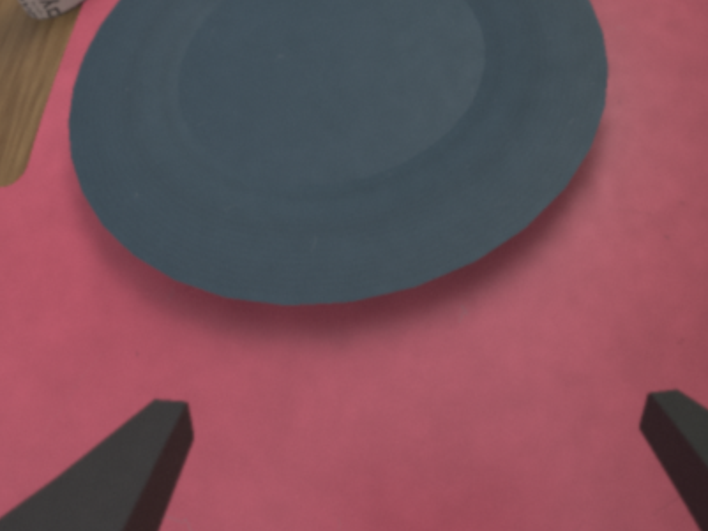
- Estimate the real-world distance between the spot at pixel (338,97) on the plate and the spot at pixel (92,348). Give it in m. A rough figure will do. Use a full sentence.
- The vector from the spot at pixel (338,97) on the plate to the spot at pixel (92,348) has a length of 0.16 metres.
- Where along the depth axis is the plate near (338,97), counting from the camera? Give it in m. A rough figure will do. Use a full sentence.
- The z-distance from the camera to the plate near (338,97) is 0.25 metres.
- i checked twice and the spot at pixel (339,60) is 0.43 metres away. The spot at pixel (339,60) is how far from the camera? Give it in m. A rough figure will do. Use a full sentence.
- The spot at pixel (339,60) sits 0.43 metres from the camera.
